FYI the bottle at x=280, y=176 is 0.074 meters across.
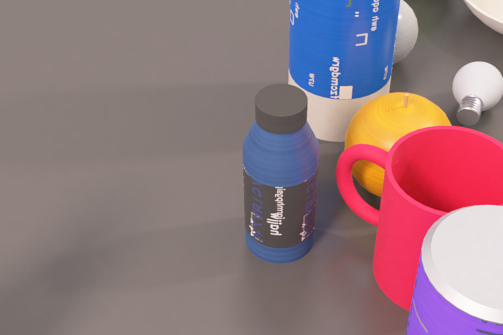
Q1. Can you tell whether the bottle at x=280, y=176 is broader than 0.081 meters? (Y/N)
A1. N

